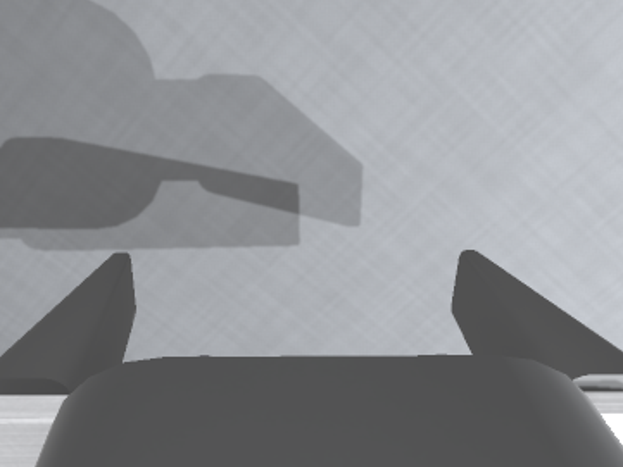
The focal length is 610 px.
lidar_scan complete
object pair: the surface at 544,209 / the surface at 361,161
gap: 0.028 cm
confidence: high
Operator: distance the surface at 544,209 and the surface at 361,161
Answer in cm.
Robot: I think there's been a mix-up: it looks like 5.4 cm, not 0.028 cm.
